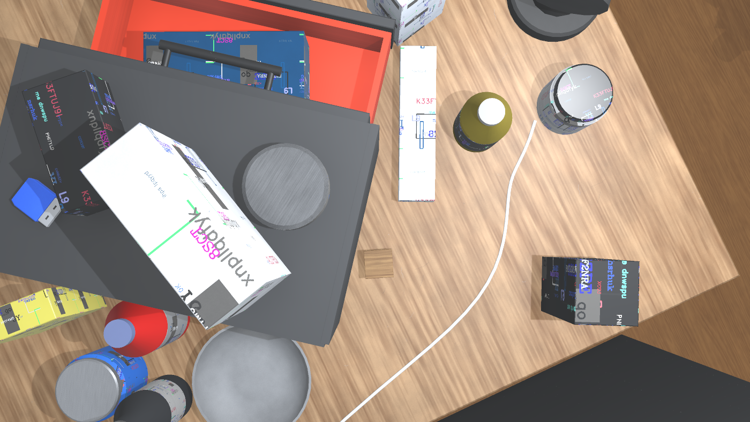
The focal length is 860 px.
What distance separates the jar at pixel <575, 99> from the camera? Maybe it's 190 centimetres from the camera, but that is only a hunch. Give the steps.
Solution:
Real span ≈ 7.0 cm
Endpoints: (560, 72), (589, 125)
Apparent span = √((589 − 560)² + (125 − 72)²) = 60 px
Distance = focal length × real span ÷ apparent span = 860 × 7.0 ÷ 60 = 100.3 cm
